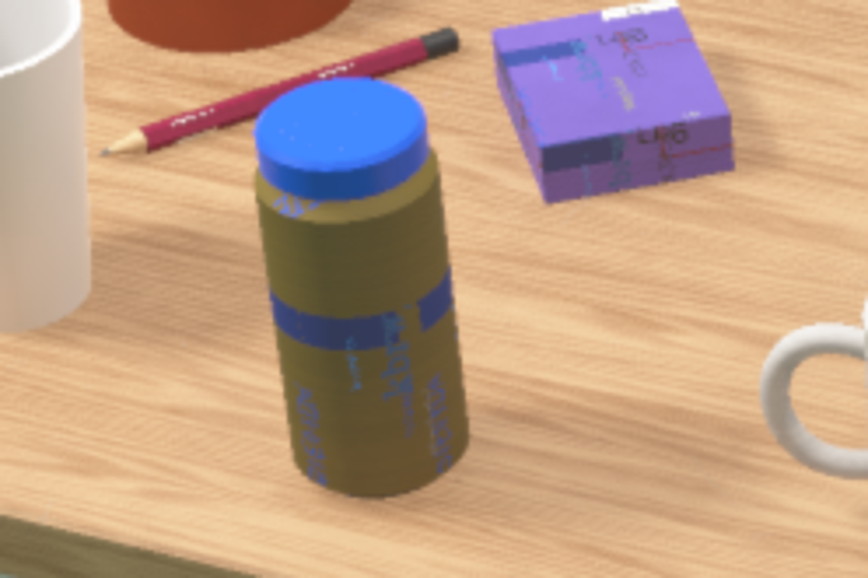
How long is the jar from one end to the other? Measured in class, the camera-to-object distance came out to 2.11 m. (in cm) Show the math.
Depth = 211.0 cm (as stated)
Edge pixels: (333, 83), (392, 496)
Span in pixels = √((392 − 333)² + (496 − 83)²) = 417 px
Focal length ≈ 4700 px
Physical span = depth × span in pixels ÷ focal length = 211.0 × 417 ÷ 4700 = 18.7 cm
